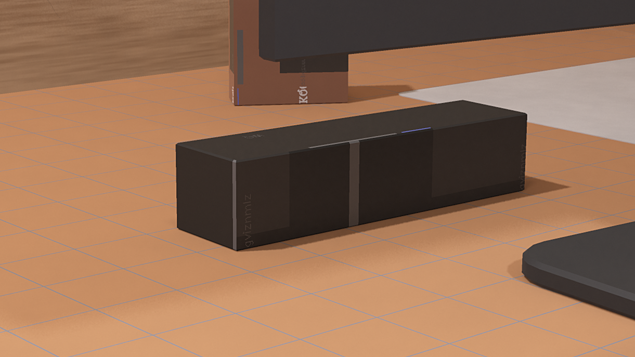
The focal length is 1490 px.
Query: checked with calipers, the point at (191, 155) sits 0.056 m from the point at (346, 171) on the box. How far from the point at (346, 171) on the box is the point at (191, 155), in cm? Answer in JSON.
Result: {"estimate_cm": 5.6}
